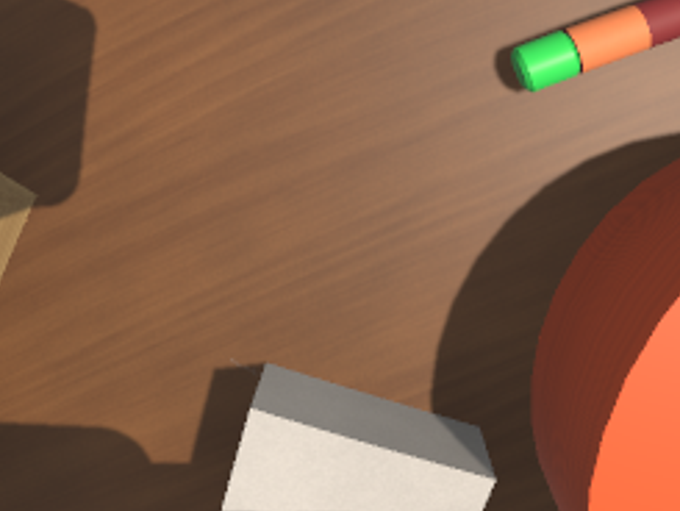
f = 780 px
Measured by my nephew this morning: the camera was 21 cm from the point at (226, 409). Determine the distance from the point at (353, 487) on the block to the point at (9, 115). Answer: 13.1 cm
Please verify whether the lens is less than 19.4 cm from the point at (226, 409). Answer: no
